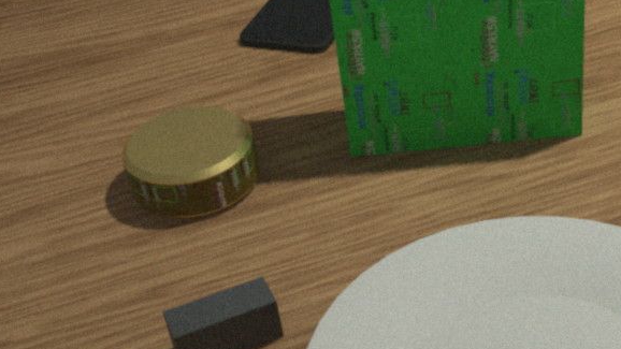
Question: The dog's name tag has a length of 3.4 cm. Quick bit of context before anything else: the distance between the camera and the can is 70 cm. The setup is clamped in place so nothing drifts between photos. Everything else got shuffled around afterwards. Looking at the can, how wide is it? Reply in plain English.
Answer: 8.1 cm wide.

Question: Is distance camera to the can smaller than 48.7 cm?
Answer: nope

